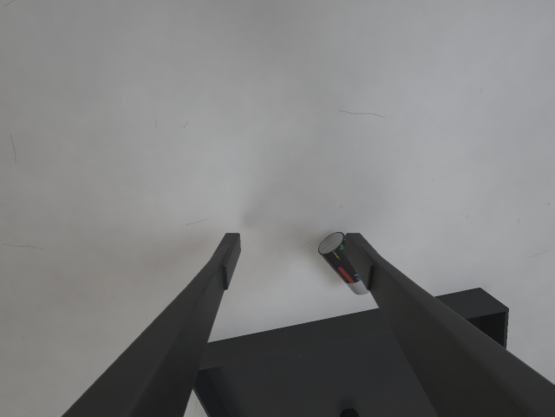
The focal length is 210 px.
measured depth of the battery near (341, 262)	17 cm
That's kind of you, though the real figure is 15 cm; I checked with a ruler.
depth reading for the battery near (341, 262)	15 cm
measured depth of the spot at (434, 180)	16 cm
